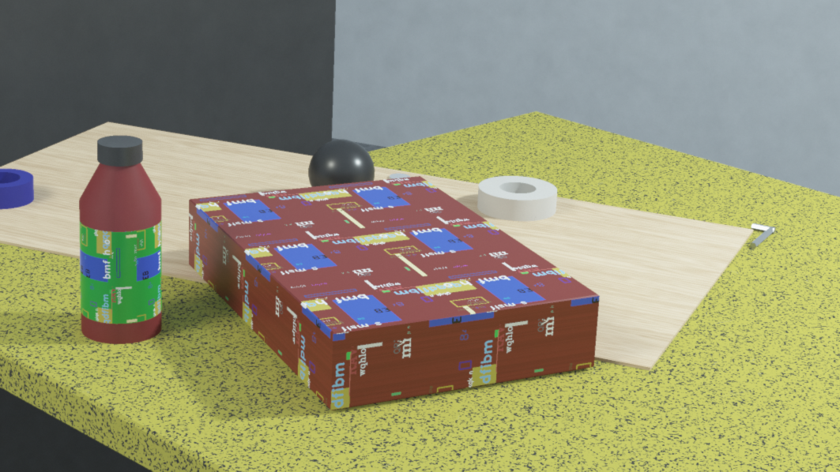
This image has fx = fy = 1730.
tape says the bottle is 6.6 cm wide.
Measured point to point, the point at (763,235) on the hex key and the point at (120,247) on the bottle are 69.6 cm apart.
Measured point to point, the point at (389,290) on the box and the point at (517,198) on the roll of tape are 41.1 cm apart.
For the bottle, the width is 6.6 cm.
